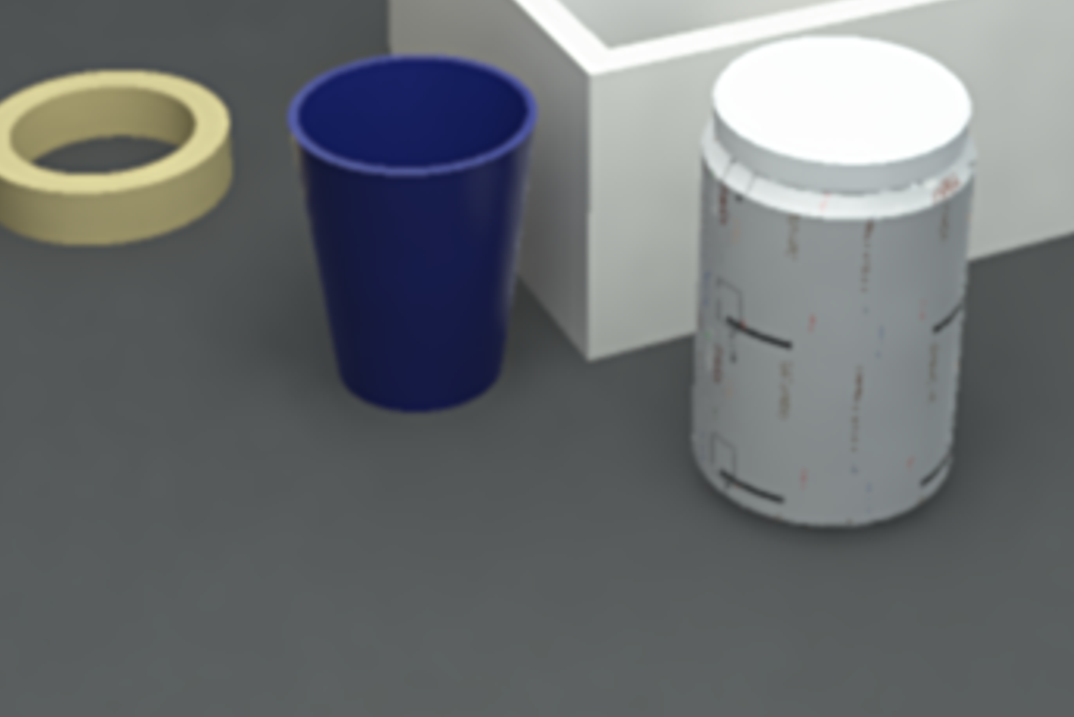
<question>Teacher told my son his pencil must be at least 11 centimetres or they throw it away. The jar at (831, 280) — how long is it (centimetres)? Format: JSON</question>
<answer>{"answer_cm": 16.1}</answer>
